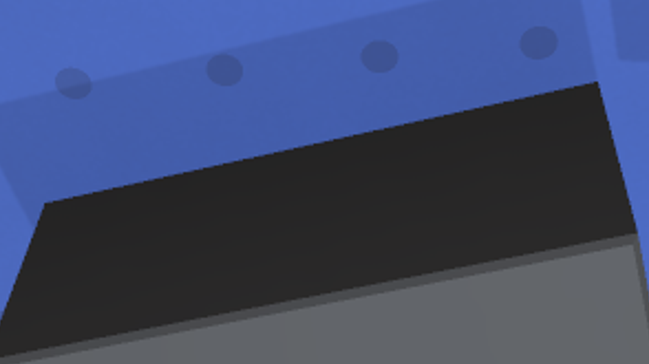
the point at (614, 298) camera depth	11.9 cm.
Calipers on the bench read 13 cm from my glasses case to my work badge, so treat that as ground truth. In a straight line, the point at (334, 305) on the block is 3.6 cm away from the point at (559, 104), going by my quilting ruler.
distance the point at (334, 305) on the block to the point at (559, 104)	3.6 cm.
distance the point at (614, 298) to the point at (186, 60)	5.5 cm.
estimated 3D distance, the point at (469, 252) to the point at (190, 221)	3.5 cm.
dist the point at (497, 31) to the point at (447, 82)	0.8 cm.
